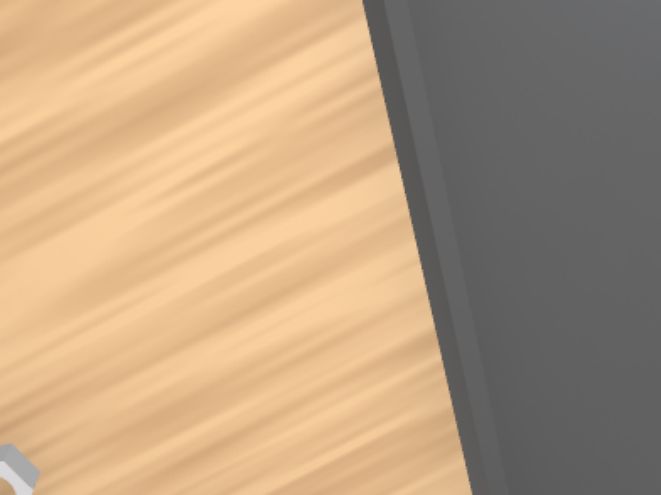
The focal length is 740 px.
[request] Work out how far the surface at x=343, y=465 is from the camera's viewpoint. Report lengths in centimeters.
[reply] 14.1 centimetres
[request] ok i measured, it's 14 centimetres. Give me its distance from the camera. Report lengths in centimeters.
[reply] 14 centimetres
